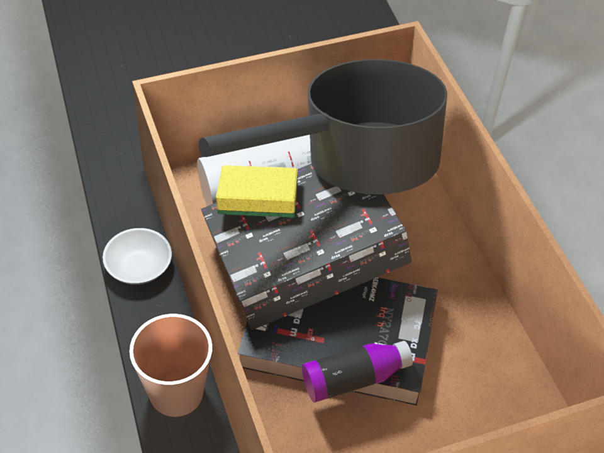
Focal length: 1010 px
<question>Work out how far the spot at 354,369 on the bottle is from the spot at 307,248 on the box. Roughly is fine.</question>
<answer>6 in</answer>
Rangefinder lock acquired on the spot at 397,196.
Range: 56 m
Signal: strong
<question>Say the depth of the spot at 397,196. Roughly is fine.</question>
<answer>About 56 in, going by the photo. Is 56 m a typo?</answer>
